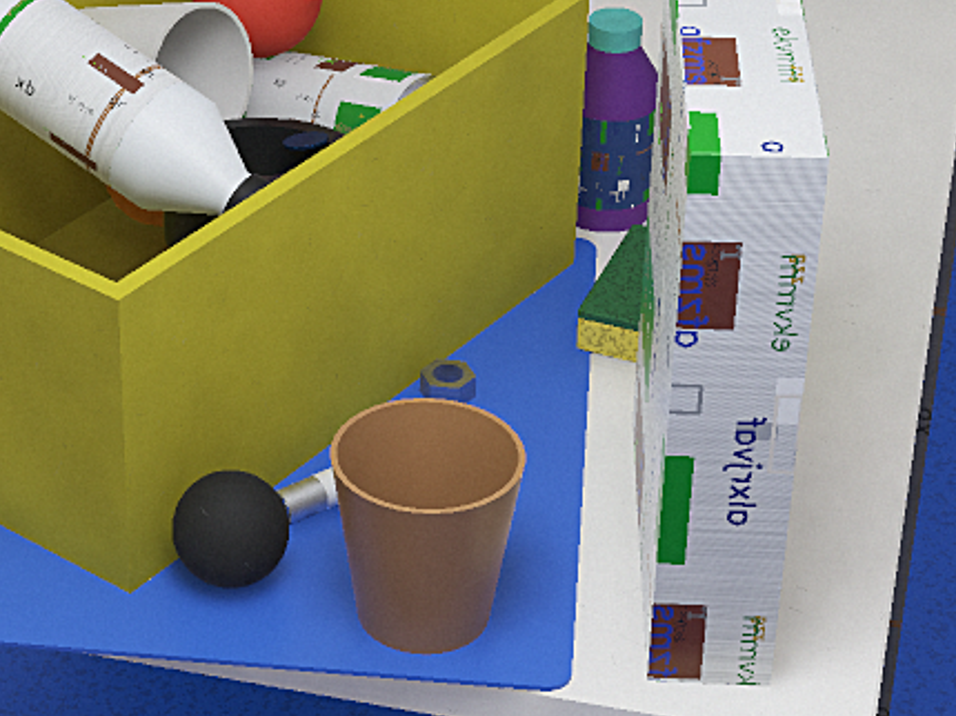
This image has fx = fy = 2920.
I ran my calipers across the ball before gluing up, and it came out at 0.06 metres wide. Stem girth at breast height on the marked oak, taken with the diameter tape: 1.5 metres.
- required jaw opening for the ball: 0.06 metres
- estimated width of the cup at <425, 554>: 0.08 metres
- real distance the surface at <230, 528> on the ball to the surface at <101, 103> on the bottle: 0.24 metres
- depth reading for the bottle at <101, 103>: 1.56 metres
